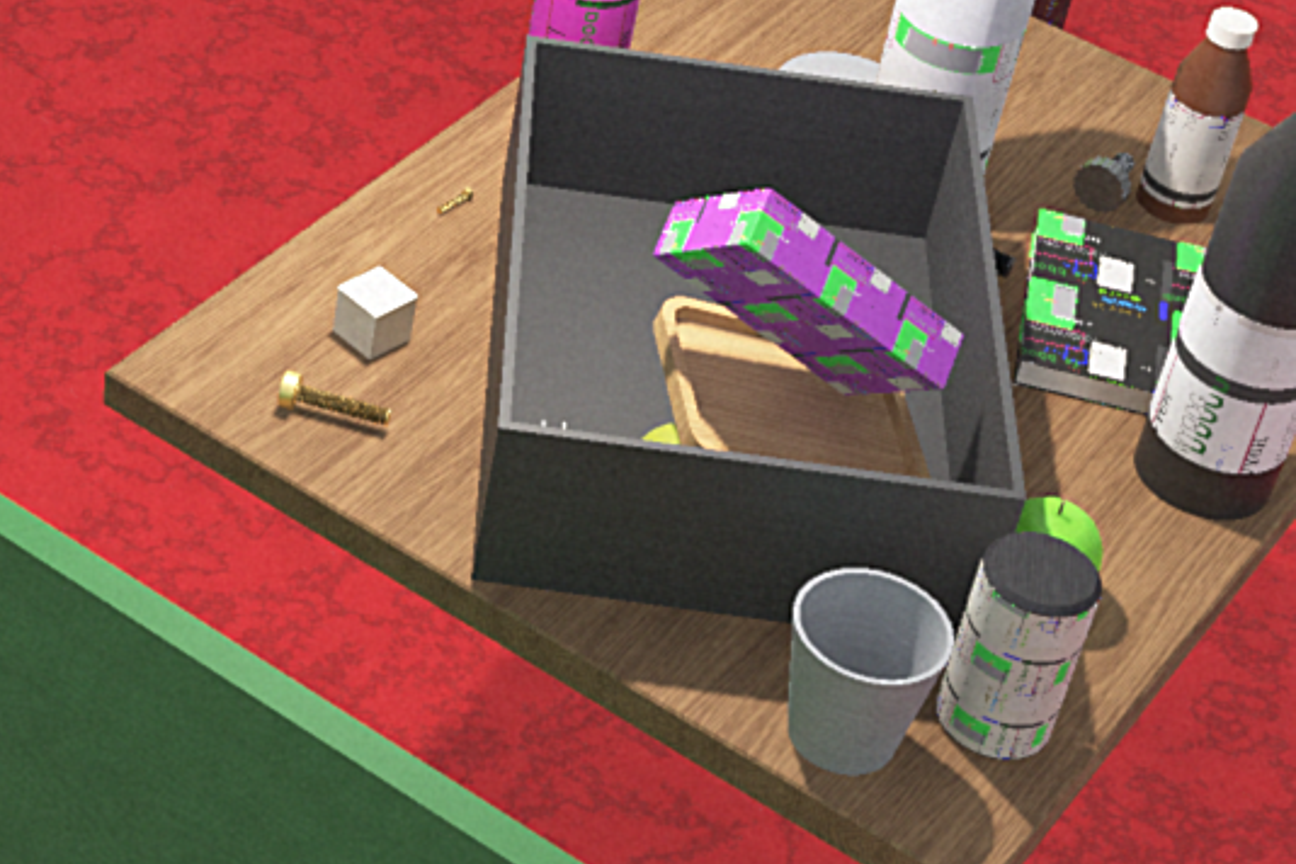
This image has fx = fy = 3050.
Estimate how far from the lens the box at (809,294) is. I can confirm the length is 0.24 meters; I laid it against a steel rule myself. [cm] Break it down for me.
True size = 24.0 cm (as stated)
Edges: (684, 202), (939, 387)
Size in the image = sqrt((939 - 684)^2 + (387 - 202)^2) = 315 px
Depth = focal length * true size / size in the image = 3050 * 24.0 / 315 = 232.4 cm
